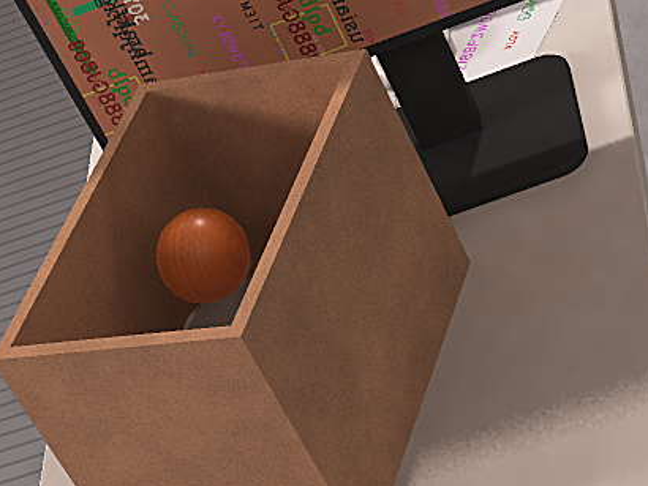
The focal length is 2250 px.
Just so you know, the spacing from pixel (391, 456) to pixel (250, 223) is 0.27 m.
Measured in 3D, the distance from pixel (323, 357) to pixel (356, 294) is 0.07 m.
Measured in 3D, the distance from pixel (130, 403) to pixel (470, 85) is 0.54 m.
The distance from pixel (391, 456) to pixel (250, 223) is 0.27 m.
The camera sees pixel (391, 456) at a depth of 1.62 m.
